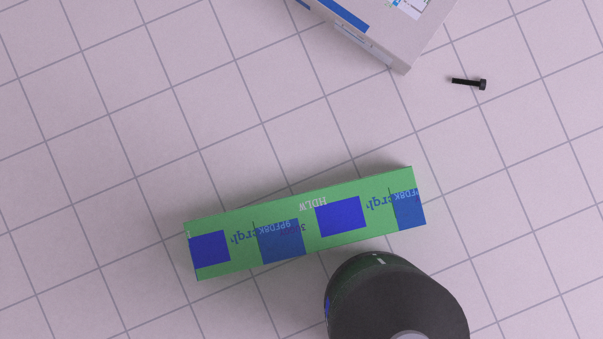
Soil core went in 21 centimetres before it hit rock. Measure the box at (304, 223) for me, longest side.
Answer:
about 18.7 centimetres
